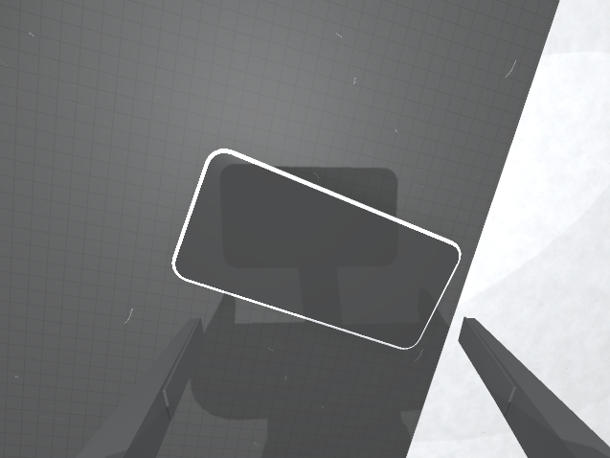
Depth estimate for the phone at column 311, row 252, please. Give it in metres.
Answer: 0.169
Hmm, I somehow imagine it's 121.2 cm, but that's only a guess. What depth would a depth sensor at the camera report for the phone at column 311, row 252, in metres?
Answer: 0.169
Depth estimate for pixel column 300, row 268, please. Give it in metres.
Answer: 0.171
